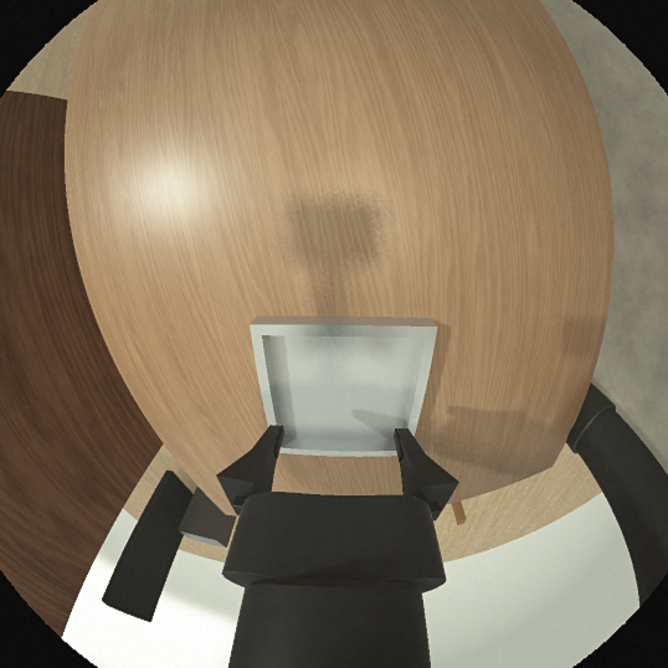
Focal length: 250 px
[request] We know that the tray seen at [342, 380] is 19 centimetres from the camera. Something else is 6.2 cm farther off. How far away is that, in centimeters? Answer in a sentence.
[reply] That comes to 25.2 cm.
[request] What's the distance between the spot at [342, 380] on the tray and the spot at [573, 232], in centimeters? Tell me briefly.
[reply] 23.2 cm
